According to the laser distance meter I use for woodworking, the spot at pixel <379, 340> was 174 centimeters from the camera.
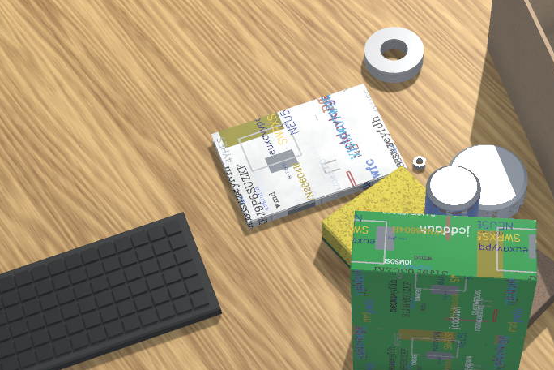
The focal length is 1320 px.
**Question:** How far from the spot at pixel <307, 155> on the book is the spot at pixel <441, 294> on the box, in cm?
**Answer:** Approx. 45.7 cm

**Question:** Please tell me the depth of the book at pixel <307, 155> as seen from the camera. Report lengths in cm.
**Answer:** Approx. 201.2 cm

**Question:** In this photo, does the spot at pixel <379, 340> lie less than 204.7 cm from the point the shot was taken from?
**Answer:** Yes

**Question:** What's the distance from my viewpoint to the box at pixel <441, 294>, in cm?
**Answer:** Approx. 162 cm

